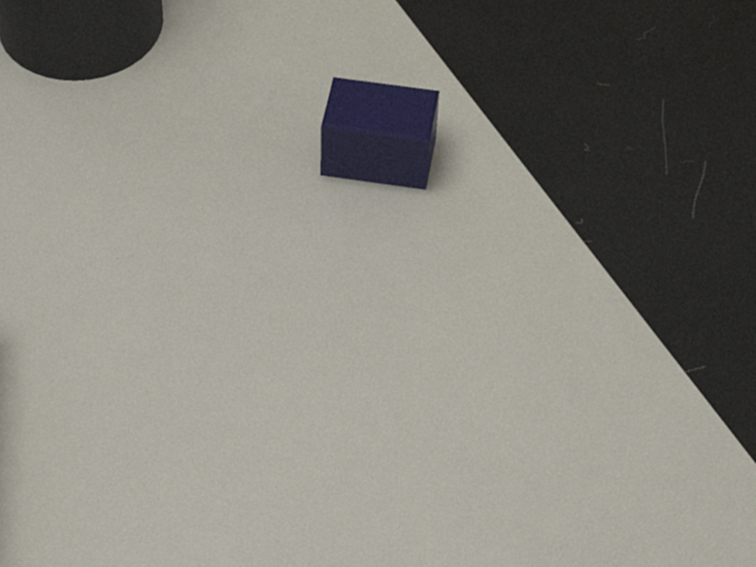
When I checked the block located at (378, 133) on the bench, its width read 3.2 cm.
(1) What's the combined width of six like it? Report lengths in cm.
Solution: 19.2
